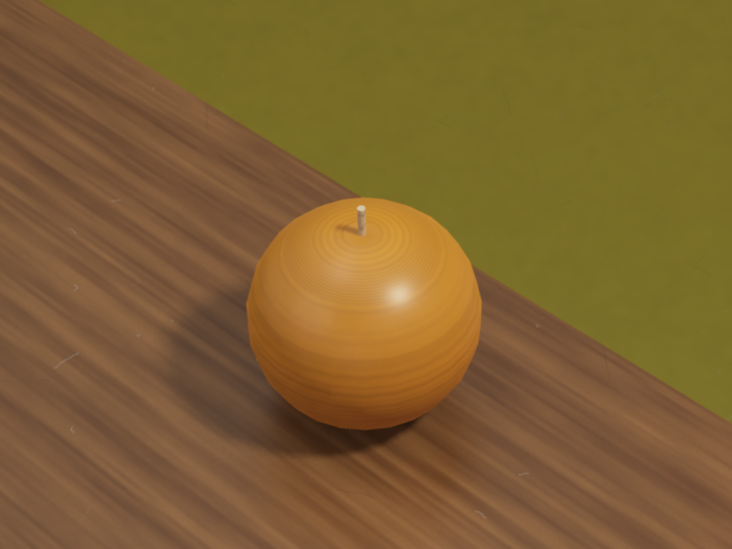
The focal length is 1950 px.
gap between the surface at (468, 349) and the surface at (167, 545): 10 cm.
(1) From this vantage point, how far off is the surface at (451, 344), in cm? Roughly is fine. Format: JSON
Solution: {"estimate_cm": 54}
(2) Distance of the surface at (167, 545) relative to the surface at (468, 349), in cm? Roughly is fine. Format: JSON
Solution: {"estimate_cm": 10}
